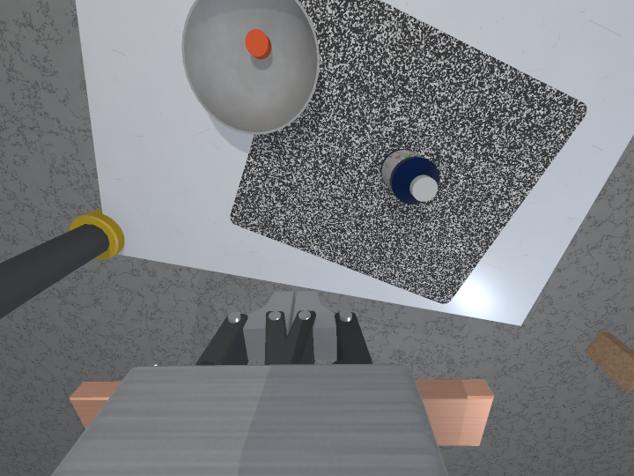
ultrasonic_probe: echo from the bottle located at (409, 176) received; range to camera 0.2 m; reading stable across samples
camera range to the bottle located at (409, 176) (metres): 0.2
